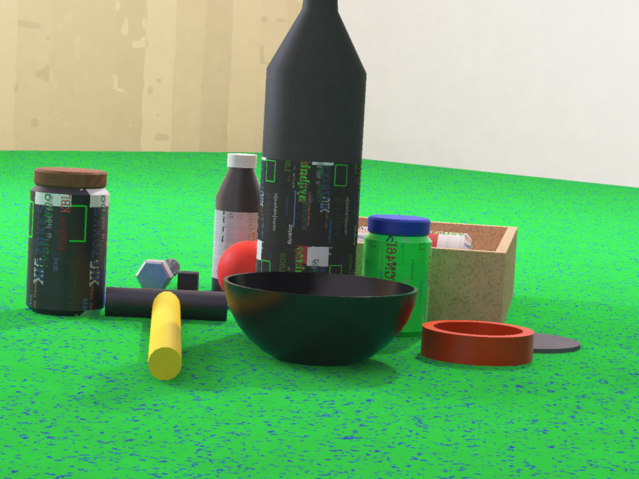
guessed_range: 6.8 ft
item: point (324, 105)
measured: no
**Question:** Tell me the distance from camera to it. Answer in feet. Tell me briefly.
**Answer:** Point (324, 105) has a depth from the camera of 5.1 ft.

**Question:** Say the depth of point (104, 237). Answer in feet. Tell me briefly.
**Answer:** Point (104, 237) sits 5.4 ft from the camera.

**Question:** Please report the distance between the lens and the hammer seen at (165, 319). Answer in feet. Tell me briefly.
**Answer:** The camera sees the hammer seen at (165, 319) at a depth of 4.8 ft.

